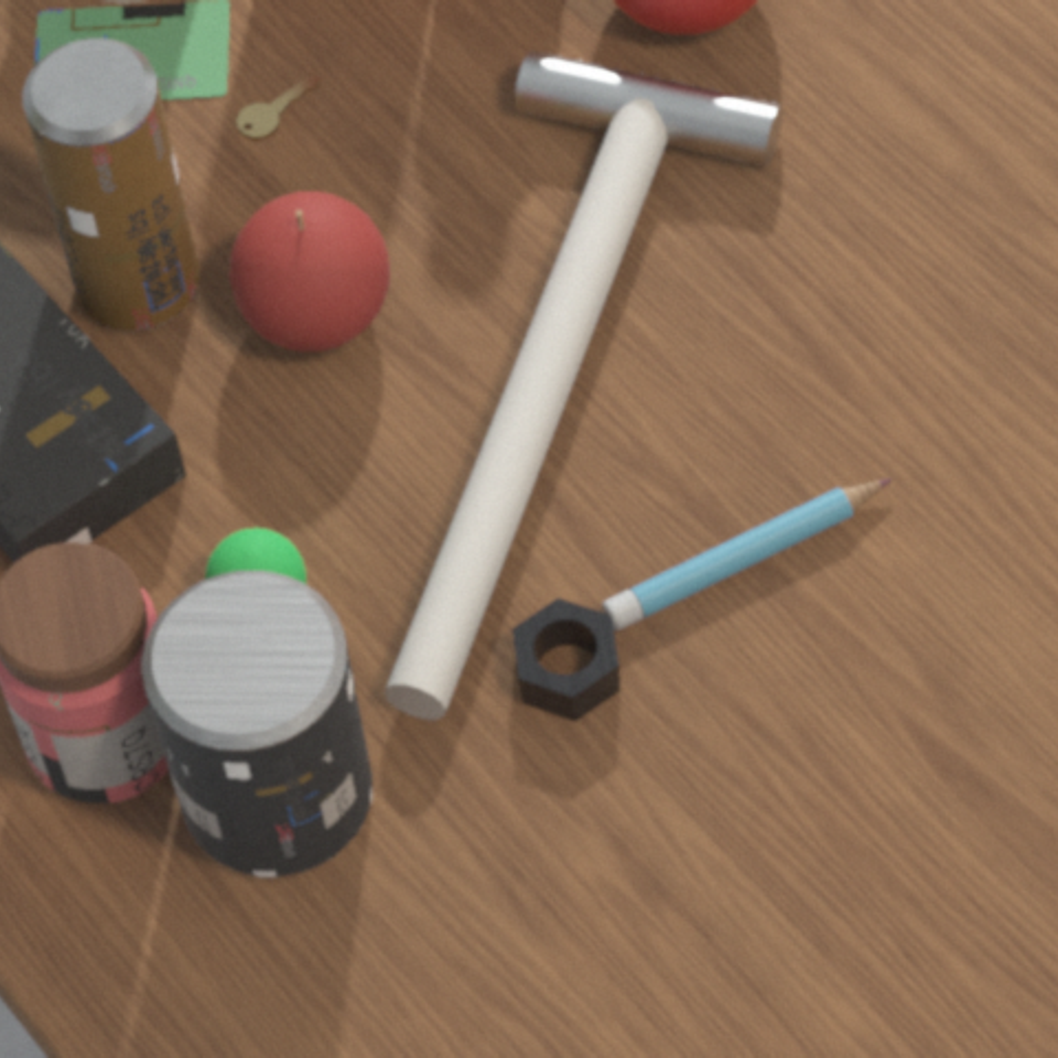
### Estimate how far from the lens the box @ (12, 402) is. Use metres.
1.44 m.

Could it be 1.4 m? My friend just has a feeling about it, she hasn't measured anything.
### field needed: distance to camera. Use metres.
1.44 m.

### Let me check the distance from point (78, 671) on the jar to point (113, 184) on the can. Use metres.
0.22 m.

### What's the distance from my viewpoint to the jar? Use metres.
1.29 m.

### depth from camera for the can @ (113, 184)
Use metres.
1.41 m.

